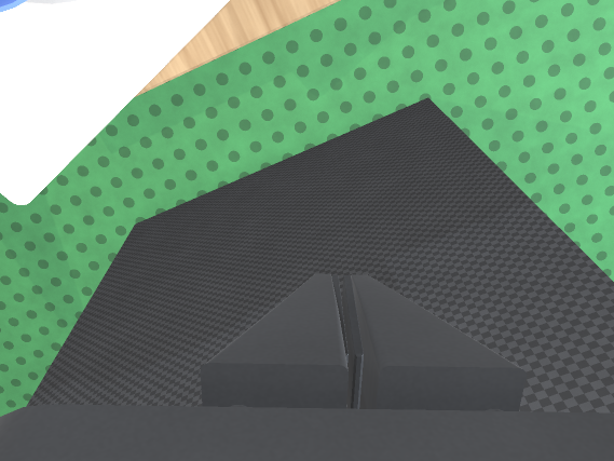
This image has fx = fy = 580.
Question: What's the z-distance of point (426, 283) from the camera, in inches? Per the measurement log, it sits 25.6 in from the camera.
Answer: 25.6 in

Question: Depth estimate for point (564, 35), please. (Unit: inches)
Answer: 46.8 in

